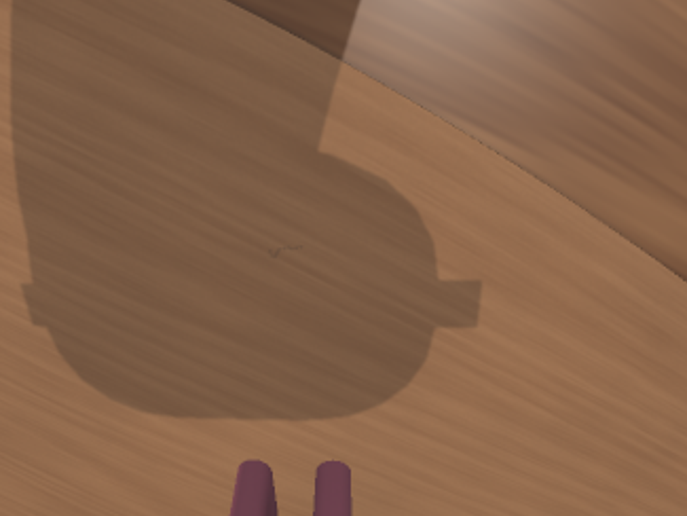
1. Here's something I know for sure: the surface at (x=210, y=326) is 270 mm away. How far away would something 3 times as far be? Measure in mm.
That would be 810 mm.
